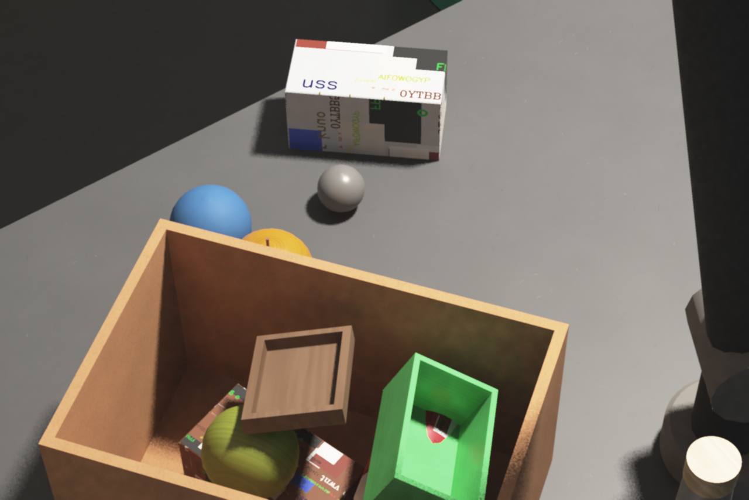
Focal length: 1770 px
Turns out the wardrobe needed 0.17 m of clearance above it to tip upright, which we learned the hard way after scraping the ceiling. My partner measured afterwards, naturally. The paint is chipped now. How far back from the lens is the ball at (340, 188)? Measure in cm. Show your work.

Physical span ≈ 3.9 cm
Endpoints: (317, 188), (364, 188)
Span in the image = 364 - 317 = 47 px
Depth = focal length * physical span / span in the image = 1770 * 3.9 / 47 = 146.9 cm
